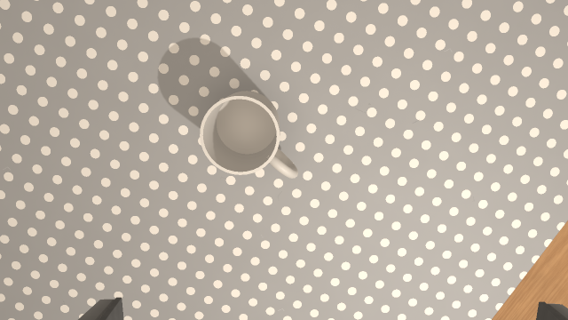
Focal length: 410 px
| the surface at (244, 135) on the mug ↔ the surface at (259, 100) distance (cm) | 9.5 |
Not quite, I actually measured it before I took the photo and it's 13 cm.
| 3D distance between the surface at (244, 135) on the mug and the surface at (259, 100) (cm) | 13 |
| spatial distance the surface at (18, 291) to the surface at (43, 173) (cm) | 22.2 |
